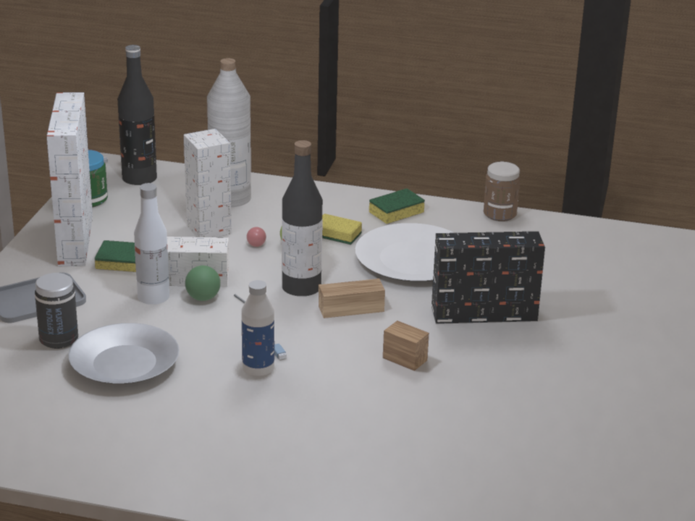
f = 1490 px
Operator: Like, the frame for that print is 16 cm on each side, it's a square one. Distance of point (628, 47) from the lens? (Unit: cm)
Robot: Approximately 641 cm.
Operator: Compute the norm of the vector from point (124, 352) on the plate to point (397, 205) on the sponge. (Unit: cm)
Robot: Around 73 cm.
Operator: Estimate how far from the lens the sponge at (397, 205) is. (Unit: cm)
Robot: Approximately 308 cm.
